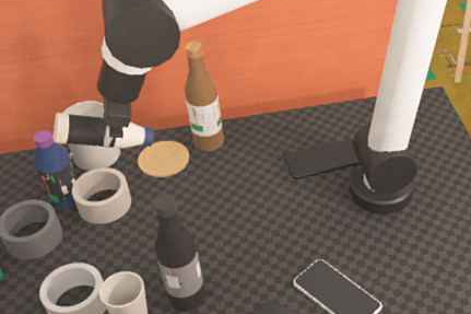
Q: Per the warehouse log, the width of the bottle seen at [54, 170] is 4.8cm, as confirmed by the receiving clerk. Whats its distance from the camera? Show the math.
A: True size ~ 4.8 cm (from the question)
Endpoints: (38, 175), (70, 162)
Size in the image = sqrt((70 - 38)**2 + (175 - 162)**2) = 35 px
Focal length ~ 710 px
Distance from the camera = focal length * true size / size in the image = 710 * 4.8 / 35 = 97.4 cm
